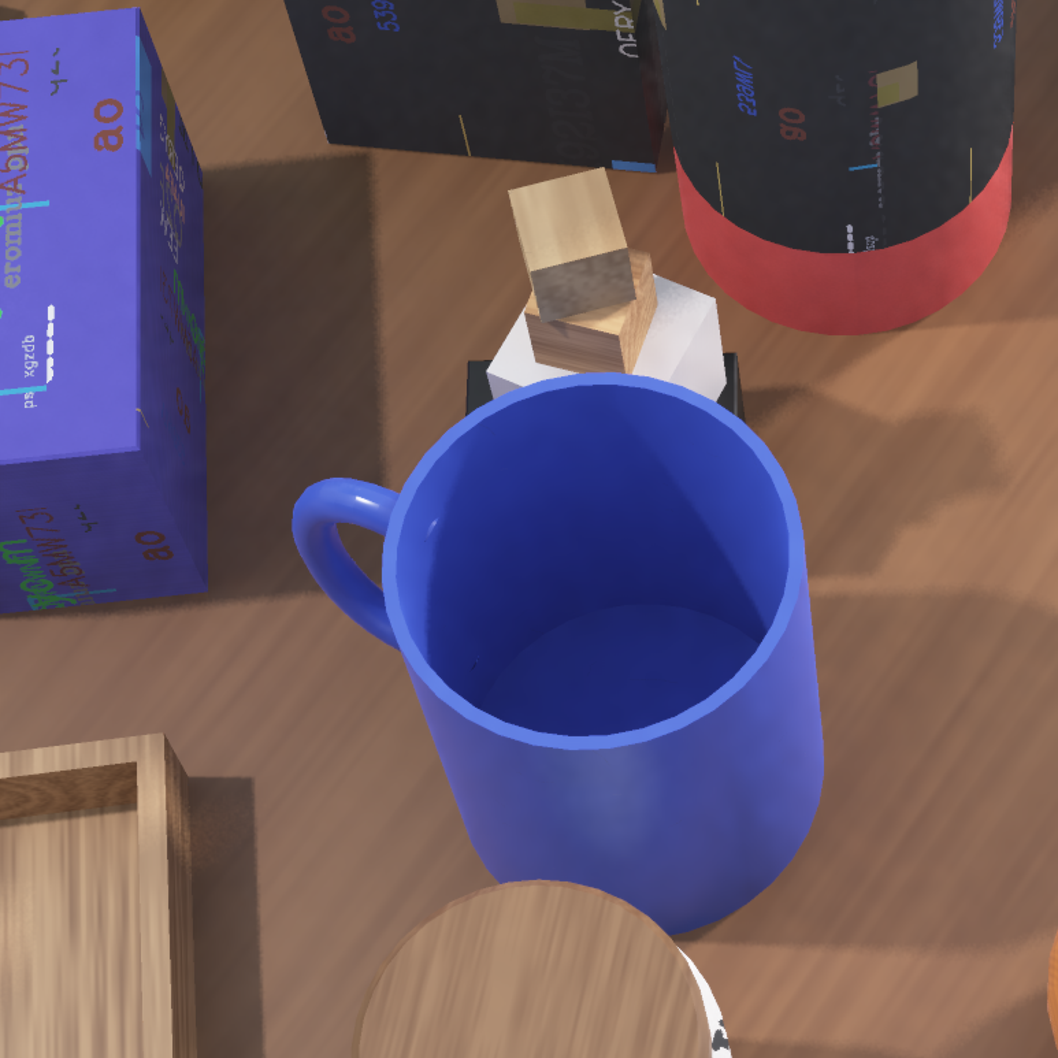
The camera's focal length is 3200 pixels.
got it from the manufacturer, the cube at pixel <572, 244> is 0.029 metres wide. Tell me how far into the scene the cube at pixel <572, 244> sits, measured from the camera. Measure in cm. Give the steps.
Actual size = 2.9 cm (your figure)
Edge pixels: (525, 256), (621, 232)
Size in pixels = sqrt((621 - 525)^2 + (256 - 232)^2) = 99 px
Depth = focal length * actual size / size in pixels = 3200 * 2.9 / 99 = 93.7 cm
